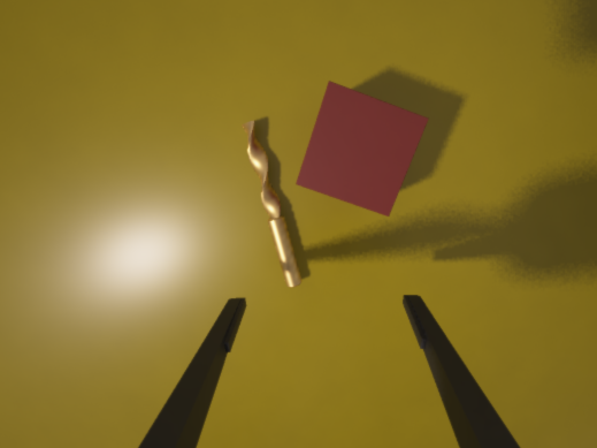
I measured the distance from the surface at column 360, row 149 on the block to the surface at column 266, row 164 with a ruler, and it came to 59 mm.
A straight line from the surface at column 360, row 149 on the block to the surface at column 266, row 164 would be 59 mm long.
